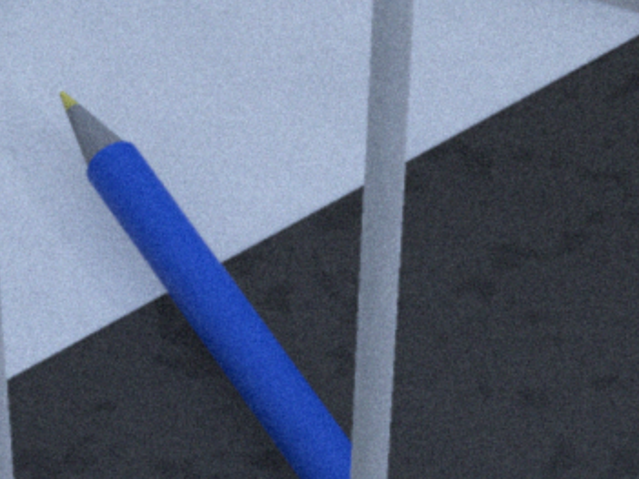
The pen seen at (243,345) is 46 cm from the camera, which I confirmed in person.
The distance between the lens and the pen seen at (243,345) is 46 cm.
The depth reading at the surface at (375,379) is 31.8 cm.
